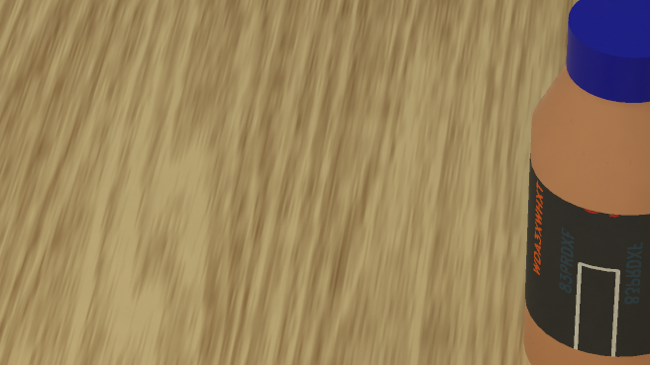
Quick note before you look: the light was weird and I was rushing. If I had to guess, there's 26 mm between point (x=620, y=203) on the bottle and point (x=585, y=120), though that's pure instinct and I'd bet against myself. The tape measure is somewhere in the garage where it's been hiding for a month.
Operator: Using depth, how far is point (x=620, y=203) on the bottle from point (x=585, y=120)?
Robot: Going straight from point (x=620, y=203) on the bottle to point (x=585, y=120) covers 22 mm.
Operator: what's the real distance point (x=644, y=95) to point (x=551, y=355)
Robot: Measured in 3D, the distance from point (x=644, y=95) to point (x=551, y=355) is 82 mm.
